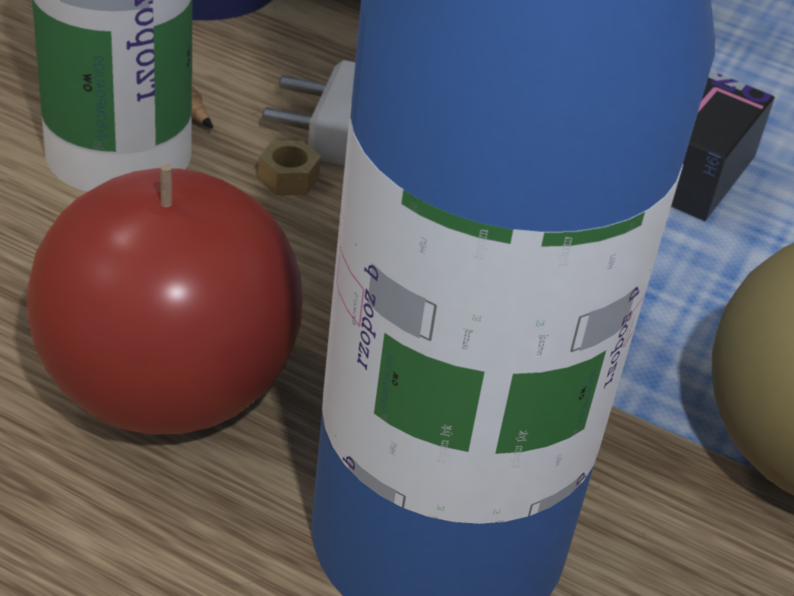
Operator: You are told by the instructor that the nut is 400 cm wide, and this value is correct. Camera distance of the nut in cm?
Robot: Around 40 cm
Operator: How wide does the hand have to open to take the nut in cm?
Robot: About 1.8 cm, going by the photo. Is 400 cm a typo?
